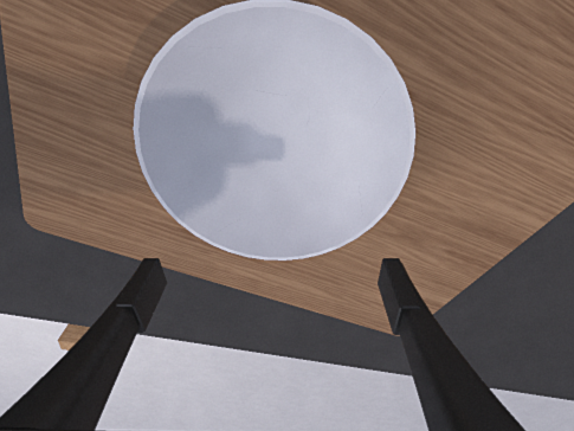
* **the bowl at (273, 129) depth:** 218 mm
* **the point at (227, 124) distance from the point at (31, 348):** 2574 mm
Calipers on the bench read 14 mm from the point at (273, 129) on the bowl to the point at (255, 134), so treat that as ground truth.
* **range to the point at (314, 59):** 180 mm
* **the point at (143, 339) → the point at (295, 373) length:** 995 mm
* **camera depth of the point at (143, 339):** 1856 mm
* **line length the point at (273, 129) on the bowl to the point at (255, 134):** 14 mm
